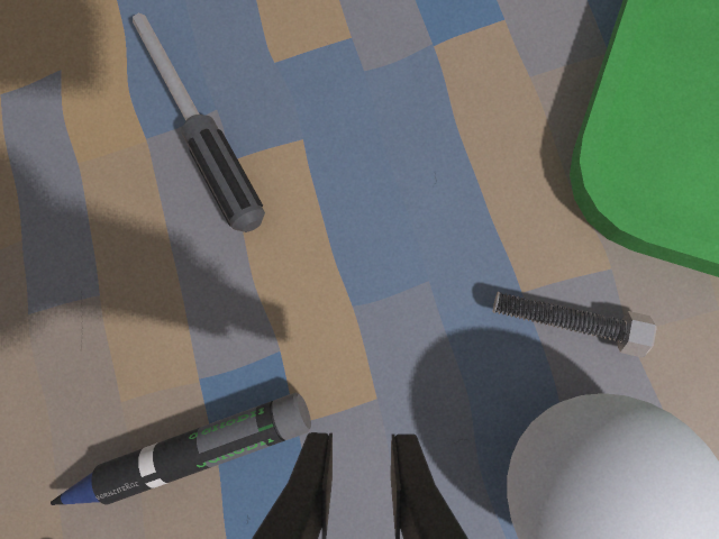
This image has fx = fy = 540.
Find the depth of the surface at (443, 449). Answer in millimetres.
Around 190 millimetres.

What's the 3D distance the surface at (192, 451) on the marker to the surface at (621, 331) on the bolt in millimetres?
Around 151 millimetres.

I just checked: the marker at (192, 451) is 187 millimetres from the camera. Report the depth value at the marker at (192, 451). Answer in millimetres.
187 millimetres.

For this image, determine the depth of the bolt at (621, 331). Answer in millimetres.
Around 180 millimetres.

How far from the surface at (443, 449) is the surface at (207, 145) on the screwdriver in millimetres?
Around 142 millimetres.

